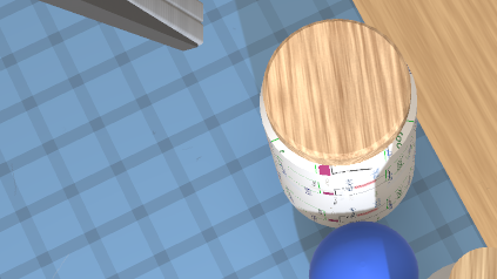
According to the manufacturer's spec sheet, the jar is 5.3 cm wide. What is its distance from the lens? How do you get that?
Actual size = 5.3 cm (given)
Endpoints: (263, 123), (415, 123)
Apparent size = 415 − 263 = 152 px
Focal length ≈ 1450 px
Depth = focal length × actual size / apparent size = 1450 × 5.3 / 152 = 50.6 cm
